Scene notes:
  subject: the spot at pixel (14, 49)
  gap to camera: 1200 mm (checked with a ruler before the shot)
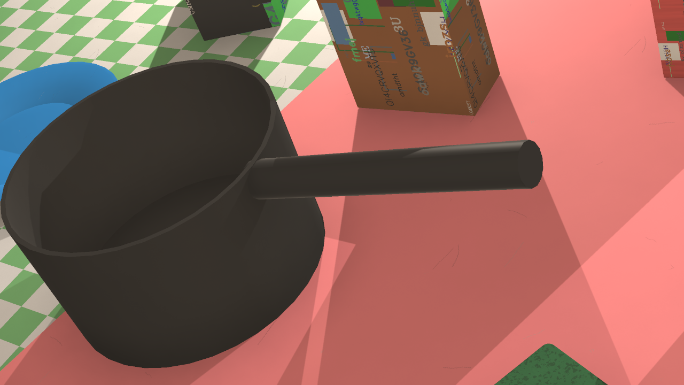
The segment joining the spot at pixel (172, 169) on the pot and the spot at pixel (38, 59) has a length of 334 mm.
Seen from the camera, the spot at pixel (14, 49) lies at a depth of 1200 mm.
